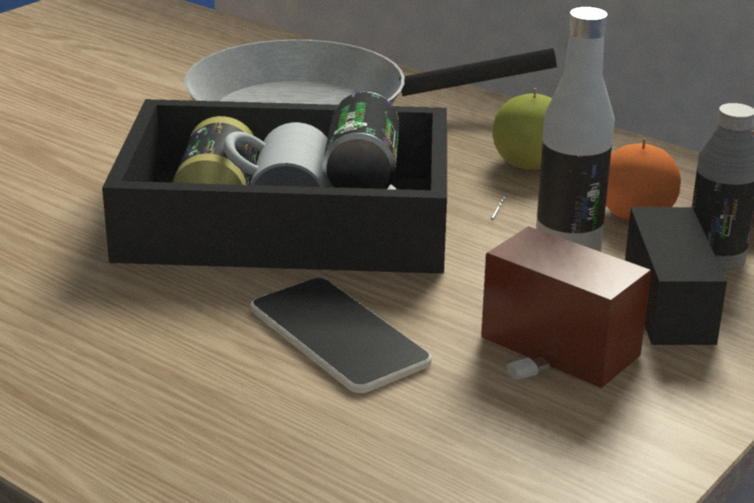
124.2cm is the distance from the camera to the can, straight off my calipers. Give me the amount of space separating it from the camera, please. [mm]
1242 mm.
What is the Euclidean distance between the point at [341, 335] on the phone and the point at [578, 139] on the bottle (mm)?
262 mm.
